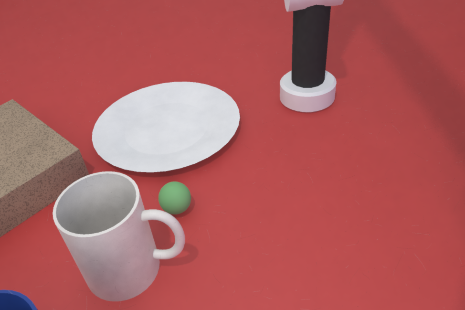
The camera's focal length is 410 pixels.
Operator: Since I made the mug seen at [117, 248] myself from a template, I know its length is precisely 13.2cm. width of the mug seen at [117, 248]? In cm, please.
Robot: 9.3cm
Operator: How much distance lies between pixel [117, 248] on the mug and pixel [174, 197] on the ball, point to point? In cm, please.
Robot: 12cm
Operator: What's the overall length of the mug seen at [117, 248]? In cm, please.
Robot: 13.2cm
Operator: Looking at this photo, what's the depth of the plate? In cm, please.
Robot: 64.4cm
